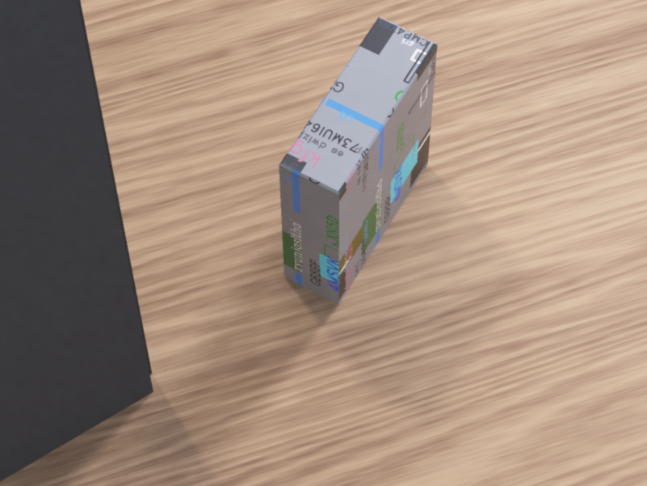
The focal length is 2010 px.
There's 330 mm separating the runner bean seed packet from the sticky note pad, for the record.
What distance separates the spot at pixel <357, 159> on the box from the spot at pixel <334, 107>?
That's roughly 23 mm.

